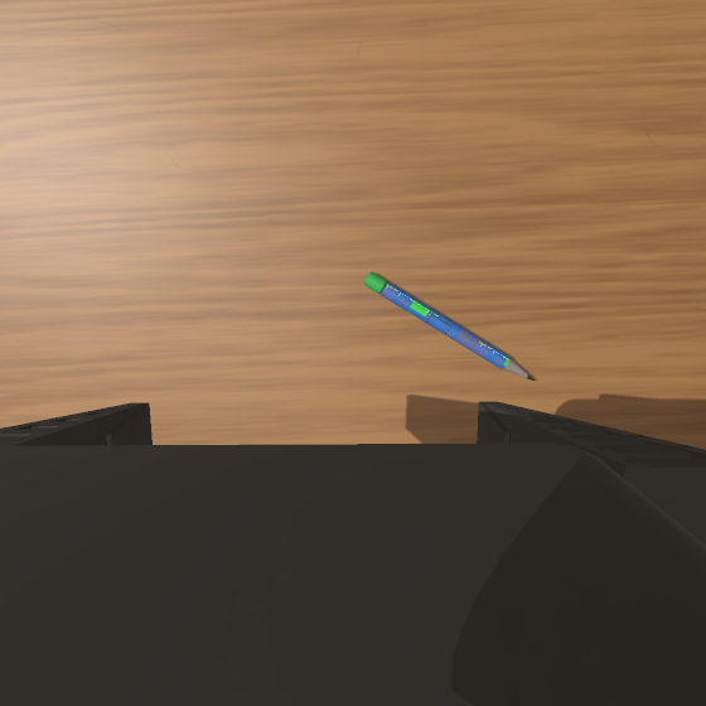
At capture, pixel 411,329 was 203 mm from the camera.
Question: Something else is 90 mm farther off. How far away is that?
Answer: That comes to 293 mm.

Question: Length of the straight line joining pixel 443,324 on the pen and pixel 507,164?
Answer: It comes to 62 mm.

